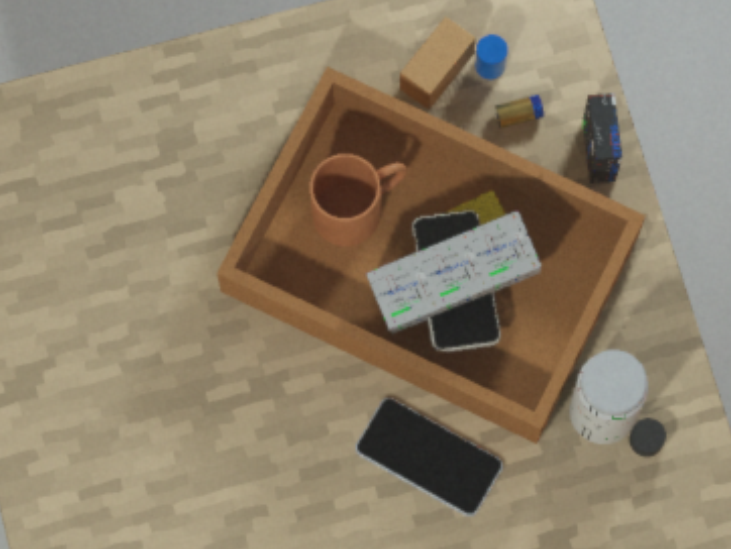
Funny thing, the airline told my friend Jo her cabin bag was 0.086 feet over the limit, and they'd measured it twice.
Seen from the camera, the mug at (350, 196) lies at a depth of 9 feet.
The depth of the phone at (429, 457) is 9 feet.
